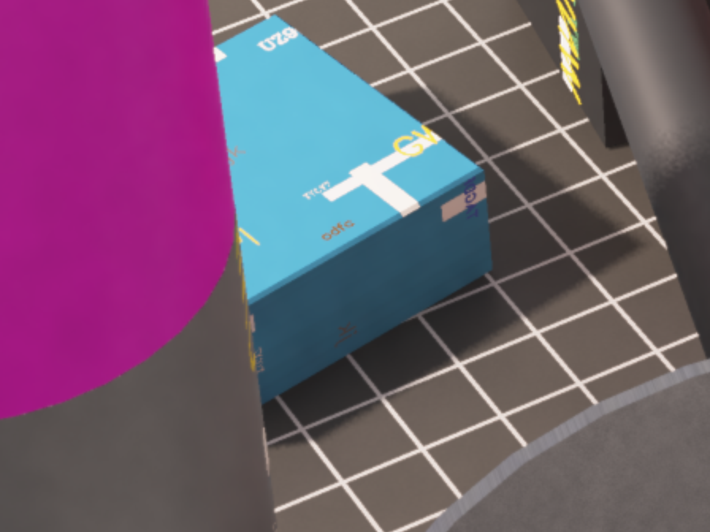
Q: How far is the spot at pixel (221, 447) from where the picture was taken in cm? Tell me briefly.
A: Somewhere near 73.3cm.
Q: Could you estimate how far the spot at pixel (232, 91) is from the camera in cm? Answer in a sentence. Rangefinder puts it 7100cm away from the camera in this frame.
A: I think there's been a mix-up: it looks like 95.4cm, not 7100cm.
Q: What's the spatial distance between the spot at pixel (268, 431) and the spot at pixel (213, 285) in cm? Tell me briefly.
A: Estimated: 20.4cm.
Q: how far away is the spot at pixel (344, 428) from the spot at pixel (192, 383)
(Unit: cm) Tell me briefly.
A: ~20cm
